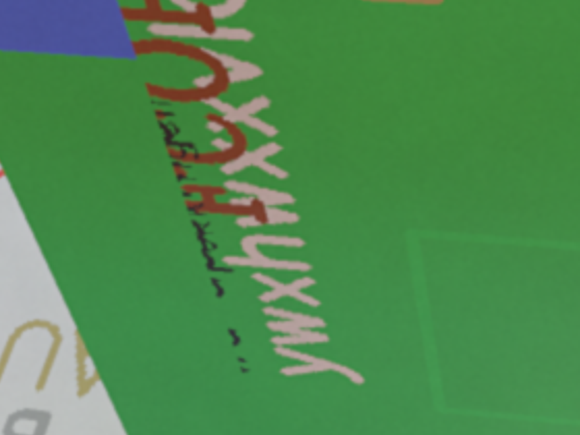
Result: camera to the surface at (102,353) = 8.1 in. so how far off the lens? 8.1 in.
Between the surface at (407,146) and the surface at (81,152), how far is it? About 1.3 in.
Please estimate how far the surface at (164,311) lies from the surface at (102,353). About 0.6 in.
